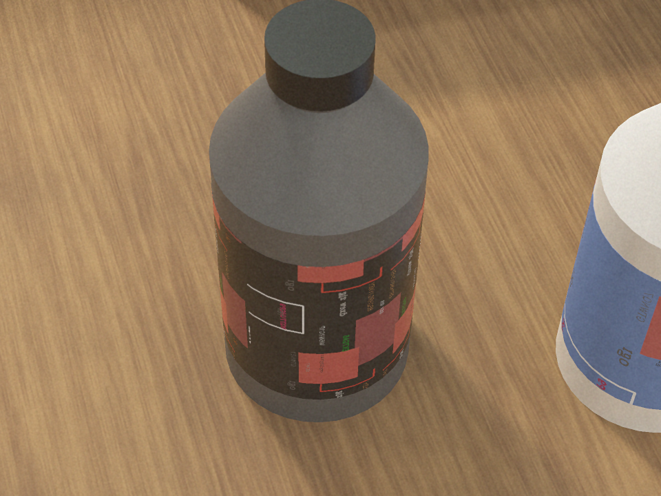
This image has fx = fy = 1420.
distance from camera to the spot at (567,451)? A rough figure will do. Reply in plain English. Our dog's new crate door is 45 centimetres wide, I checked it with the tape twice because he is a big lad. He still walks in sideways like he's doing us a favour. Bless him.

It's 48 centimetres away.

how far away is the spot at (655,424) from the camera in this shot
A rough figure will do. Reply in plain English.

Its depth is about 48 centimetres.

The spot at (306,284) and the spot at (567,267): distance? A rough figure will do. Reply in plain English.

Somewhere around 14 centimetres.

